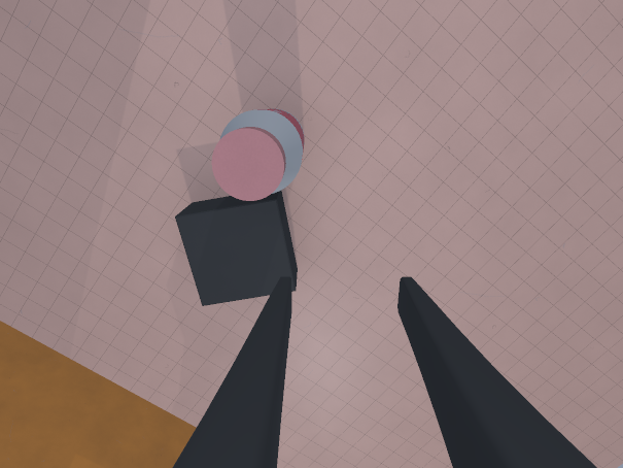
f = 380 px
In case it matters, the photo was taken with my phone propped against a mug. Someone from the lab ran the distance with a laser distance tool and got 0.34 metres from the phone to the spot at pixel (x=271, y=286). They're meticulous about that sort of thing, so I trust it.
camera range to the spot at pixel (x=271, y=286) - 0.34 metres.
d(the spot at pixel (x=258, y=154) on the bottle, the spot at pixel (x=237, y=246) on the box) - 0.154 metres.
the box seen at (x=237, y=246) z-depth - 0.328 metres.
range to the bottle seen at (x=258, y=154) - 0.188 metres.
